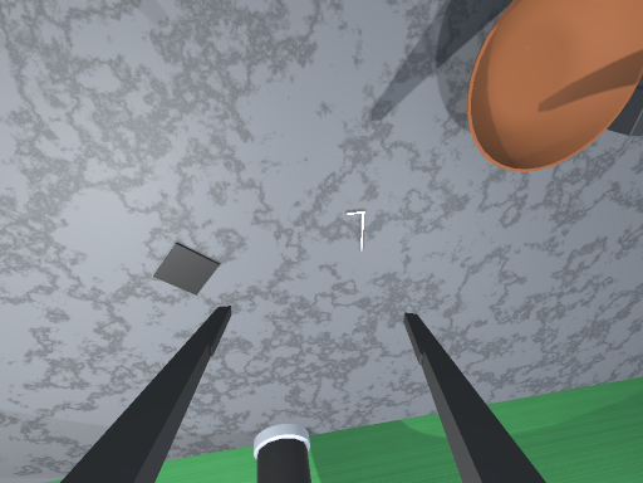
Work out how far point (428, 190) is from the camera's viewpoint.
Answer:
13.9 inches
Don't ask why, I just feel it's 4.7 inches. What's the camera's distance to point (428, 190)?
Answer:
13.9 inches
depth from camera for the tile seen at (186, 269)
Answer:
13.8 inches
